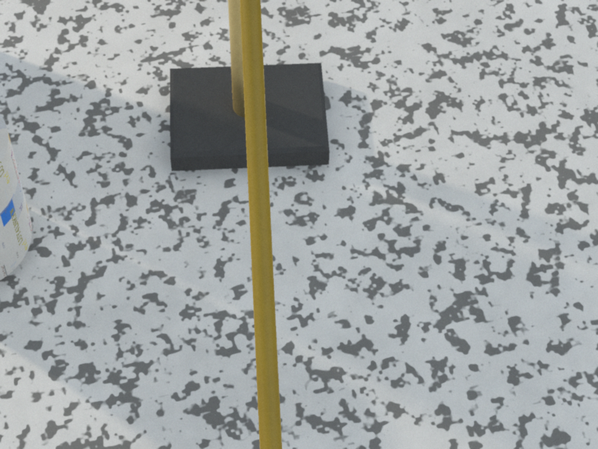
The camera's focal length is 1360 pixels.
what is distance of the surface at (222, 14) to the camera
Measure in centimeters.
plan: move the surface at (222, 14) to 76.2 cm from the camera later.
77.2
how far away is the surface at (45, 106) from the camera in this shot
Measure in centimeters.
73.1
